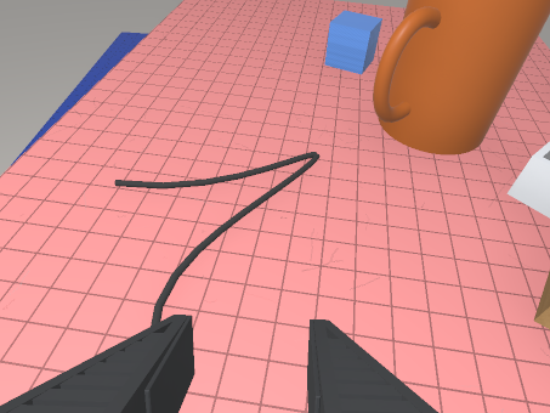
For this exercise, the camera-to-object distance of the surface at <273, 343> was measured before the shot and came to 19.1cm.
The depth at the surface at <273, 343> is 19.1cm.
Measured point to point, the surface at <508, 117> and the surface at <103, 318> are 39.7cm apart.
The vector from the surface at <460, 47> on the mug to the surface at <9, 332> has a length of 32.9cm.
